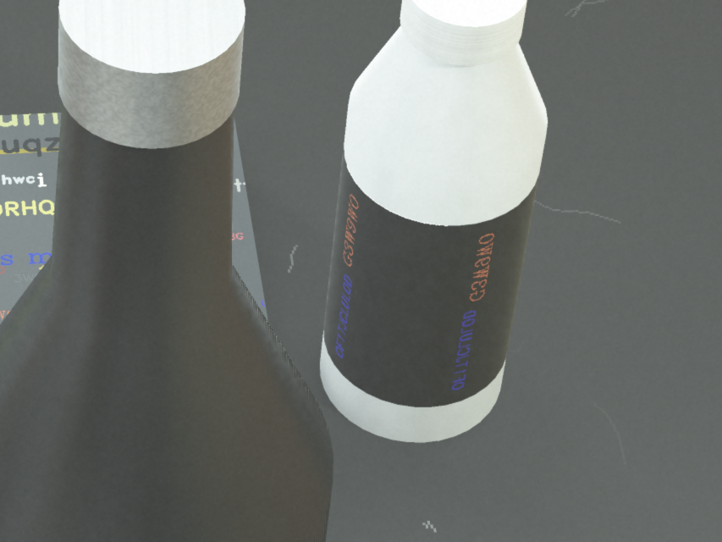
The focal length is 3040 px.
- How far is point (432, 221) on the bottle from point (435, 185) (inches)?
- 0.5in.
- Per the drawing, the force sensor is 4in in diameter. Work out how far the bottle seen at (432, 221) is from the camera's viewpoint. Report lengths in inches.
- 29.9in.
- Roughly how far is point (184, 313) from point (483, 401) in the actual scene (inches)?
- 12.1in.
